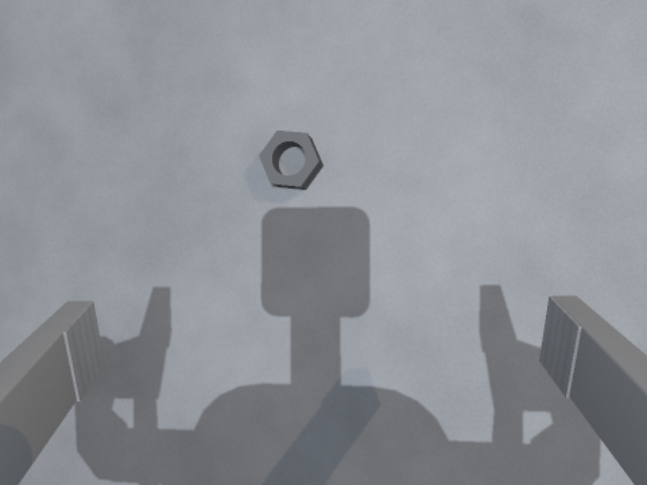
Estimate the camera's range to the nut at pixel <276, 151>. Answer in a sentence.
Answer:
It's about 18.9 cm away.
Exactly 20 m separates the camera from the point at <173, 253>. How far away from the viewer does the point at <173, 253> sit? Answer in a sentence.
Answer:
About 20.2 cm, going by the photo. Is 20 m a typo?
